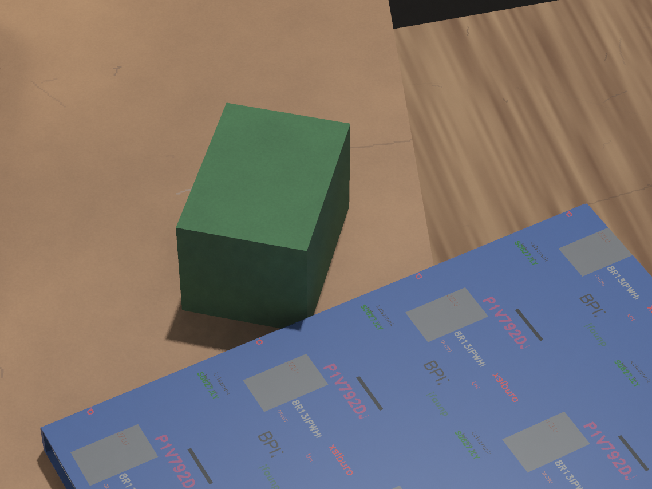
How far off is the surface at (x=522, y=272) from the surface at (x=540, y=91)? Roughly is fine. About 4 inches
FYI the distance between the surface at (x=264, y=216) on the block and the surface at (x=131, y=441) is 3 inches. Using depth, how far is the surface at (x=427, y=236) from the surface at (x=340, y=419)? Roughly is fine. About 3 inches
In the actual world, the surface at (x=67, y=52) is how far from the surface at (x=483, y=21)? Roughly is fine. About 6 inches
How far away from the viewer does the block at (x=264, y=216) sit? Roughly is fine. About 24 inches
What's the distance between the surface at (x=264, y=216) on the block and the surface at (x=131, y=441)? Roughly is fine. 3 inches
